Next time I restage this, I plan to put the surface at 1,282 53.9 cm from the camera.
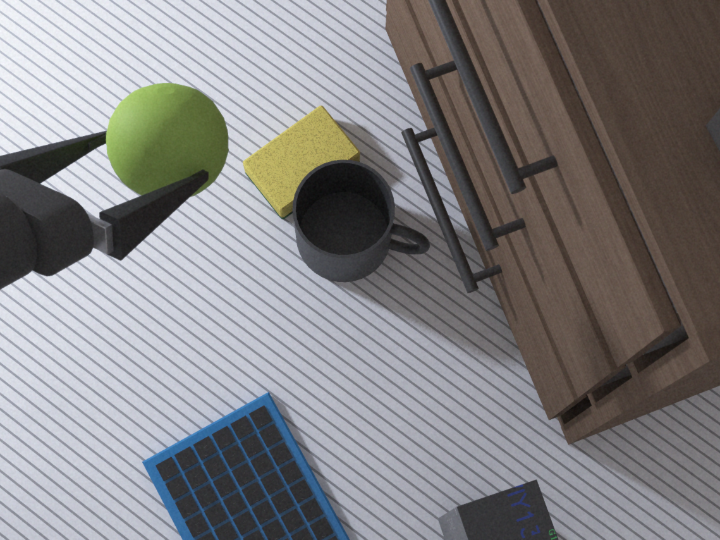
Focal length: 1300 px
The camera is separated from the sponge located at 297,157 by 121.9 cm.
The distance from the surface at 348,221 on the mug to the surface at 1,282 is 52.2 cm.
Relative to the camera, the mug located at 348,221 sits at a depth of 123.5 cm.
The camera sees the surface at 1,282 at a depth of 75.4 cm.
